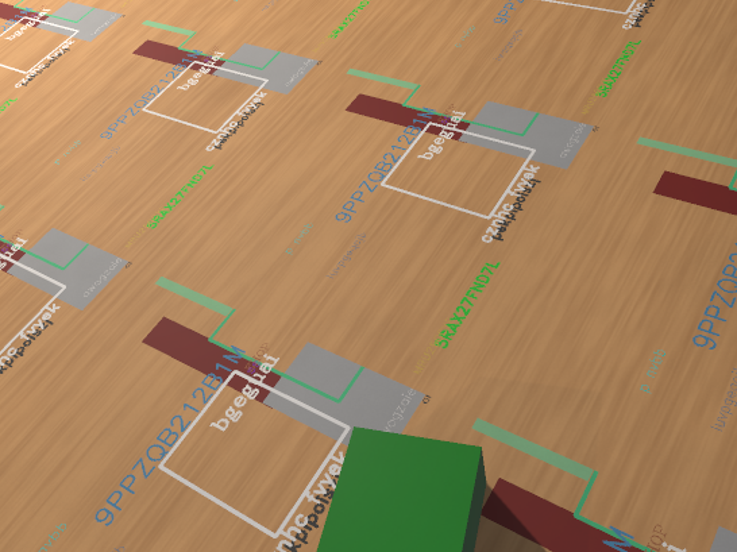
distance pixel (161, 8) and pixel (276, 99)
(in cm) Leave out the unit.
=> 14.9
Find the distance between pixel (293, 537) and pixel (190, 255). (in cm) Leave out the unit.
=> 15.3
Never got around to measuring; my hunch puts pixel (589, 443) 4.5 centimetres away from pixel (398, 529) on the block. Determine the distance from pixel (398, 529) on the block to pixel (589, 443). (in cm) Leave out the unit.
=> 8
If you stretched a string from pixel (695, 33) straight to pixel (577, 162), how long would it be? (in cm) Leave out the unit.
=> 11.4
